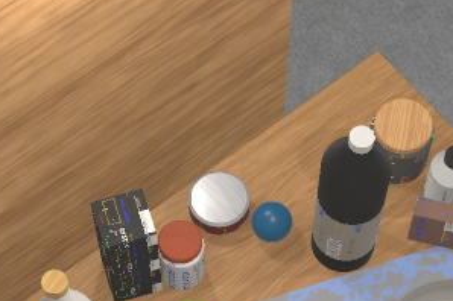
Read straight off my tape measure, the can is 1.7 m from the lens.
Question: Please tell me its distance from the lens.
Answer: According to the information above, 1.7 m.

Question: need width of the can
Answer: 0.07 m wide.

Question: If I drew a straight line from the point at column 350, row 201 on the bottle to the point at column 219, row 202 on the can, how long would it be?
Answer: I get 0.22 m.

